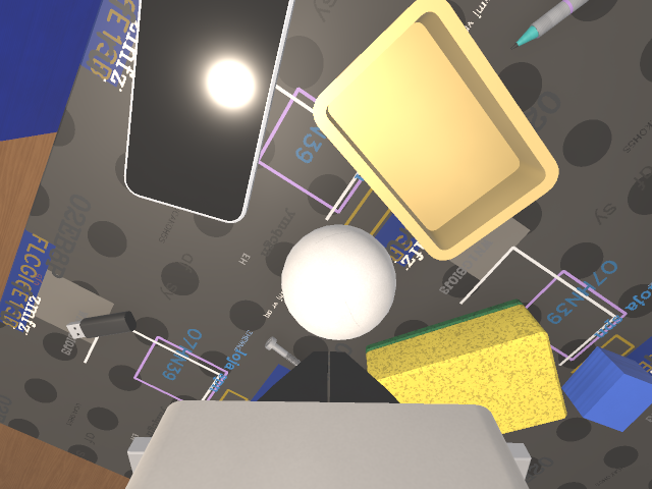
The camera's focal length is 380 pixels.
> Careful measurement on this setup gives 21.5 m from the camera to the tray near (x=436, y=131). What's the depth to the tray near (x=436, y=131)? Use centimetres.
That 21.5 m doesn't fit this picture. I'd estimate 21.5 cm.
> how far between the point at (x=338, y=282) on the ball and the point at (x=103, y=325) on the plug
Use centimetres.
Around 19 cm.
